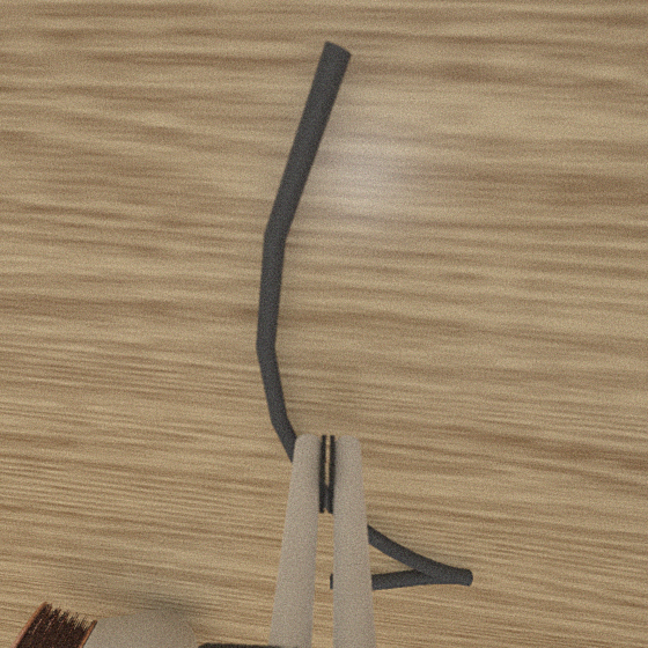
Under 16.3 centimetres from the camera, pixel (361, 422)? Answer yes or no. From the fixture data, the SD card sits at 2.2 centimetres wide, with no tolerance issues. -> Yes
